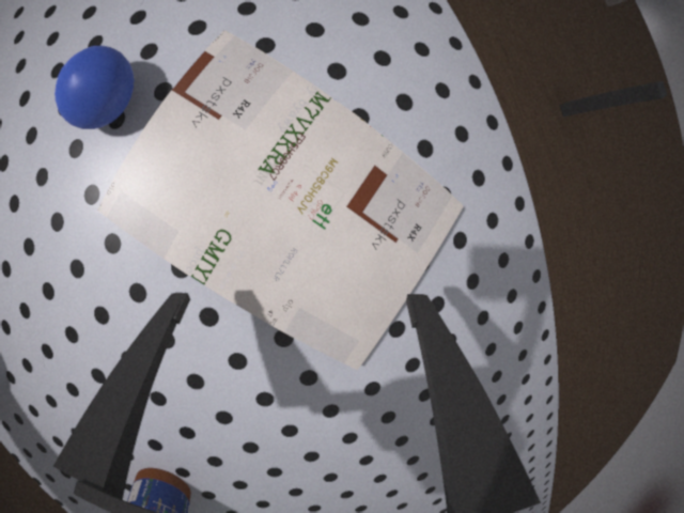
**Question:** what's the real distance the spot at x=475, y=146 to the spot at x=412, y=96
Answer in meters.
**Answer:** Approximately 0.069 m.

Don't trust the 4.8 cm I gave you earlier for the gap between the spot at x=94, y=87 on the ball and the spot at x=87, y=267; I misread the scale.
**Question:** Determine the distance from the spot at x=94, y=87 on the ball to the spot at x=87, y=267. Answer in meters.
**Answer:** Approximately 0.128 m.

